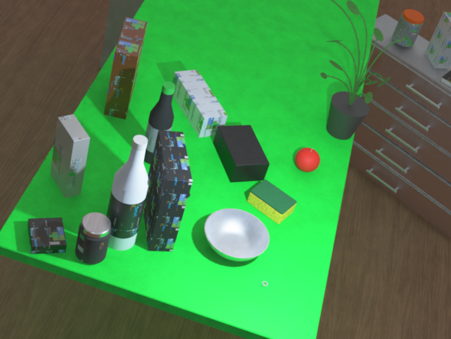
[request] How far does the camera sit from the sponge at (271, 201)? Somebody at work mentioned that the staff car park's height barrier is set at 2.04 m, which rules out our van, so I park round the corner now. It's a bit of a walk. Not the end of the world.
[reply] Approx. 2.11 m.
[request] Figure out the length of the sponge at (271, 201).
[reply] Approx. 0.11 m.
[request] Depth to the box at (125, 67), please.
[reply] Approx. 2.16 m.
